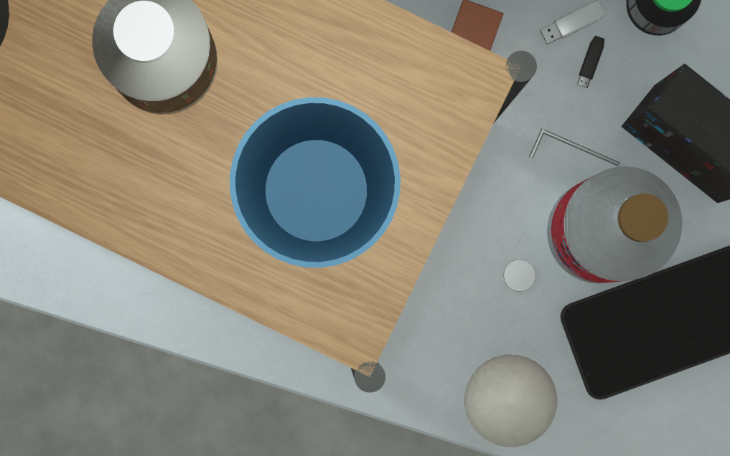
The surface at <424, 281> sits 2.05 m from the camera.
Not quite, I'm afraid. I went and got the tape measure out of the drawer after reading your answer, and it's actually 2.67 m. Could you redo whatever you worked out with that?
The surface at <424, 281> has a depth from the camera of 2.67 m.
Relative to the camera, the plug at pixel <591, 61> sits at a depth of 2.67 m.
